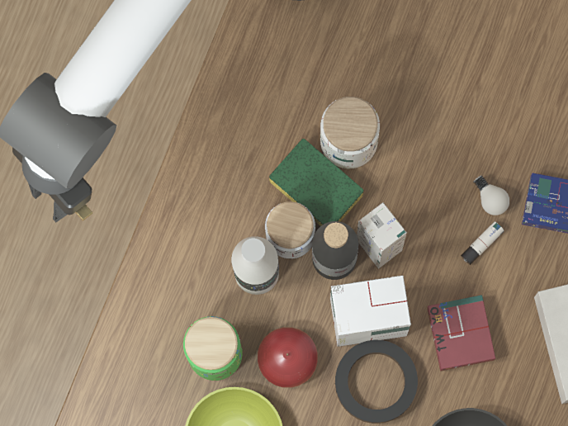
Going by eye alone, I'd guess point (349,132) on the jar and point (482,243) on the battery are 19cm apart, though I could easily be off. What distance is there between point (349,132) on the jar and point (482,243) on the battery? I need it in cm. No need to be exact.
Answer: Estimated: 25cm.
